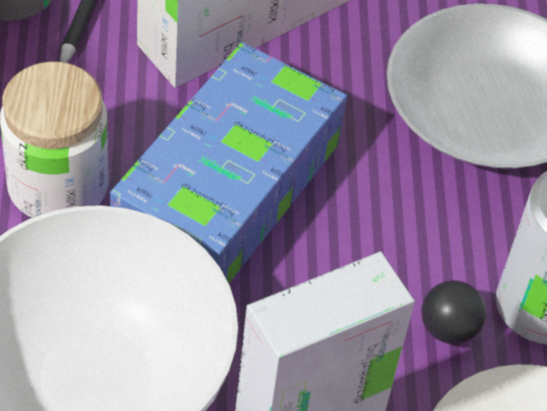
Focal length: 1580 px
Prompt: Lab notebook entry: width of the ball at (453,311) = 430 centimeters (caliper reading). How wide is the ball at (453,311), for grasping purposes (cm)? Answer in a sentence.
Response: It looks closer to 4.2 centimeters, so I'd double-check that 430 centimeters.

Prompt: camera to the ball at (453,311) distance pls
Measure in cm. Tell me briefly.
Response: 103.6 centimeters or so.

